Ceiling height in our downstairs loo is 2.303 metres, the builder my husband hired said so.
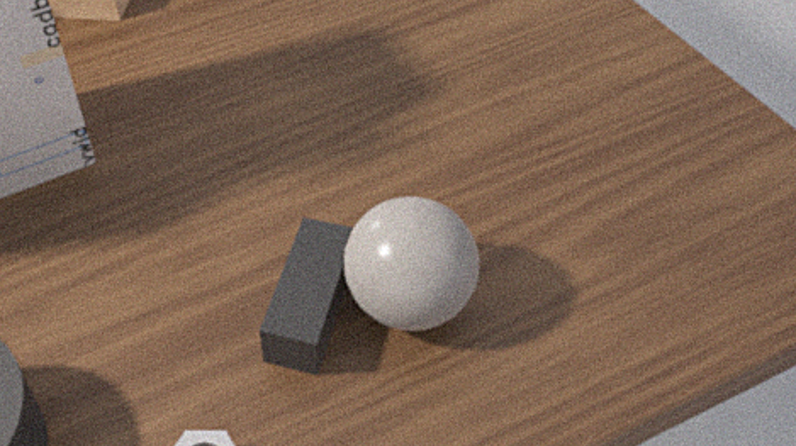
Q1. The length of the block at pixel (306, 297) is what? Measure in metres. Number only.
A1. 0.079

